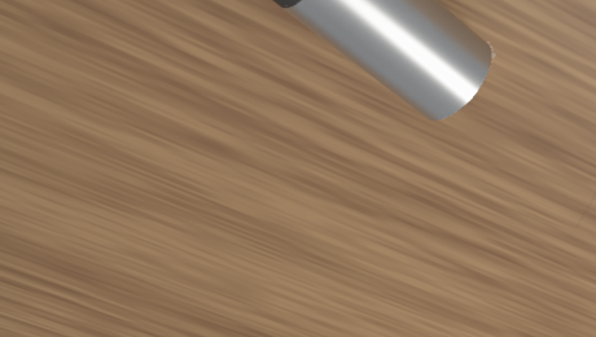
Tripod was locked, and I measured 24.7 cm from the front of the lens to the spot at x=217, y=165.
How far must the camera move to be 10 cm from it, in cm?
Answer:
14.7
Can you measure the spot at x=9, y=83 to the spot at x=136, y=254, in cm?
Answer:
6.1
